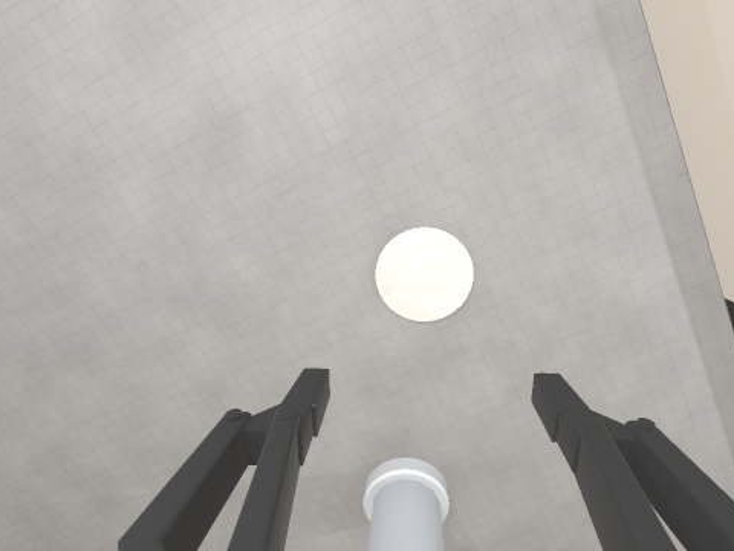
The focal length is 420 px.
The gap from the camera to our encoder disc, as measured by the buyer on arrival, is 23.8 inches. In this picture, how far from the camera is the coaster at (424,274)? Roughly 14.8 inches
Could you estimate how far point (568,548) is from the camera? Roughly 17.8 inches
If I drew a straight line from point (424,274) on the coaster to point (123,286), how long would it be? Roughly 11.2 inches
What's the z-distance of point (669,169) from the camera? Roughly 13.1 inches
